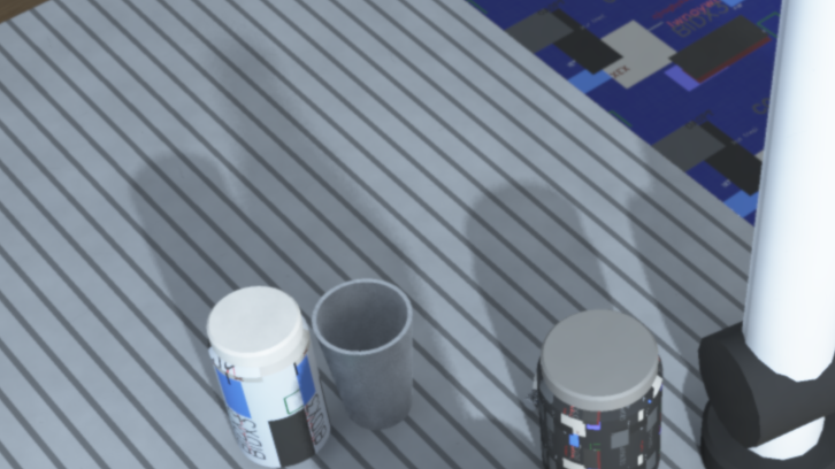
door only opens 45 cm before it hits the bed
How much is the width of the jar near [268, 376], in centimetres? ~7 cm
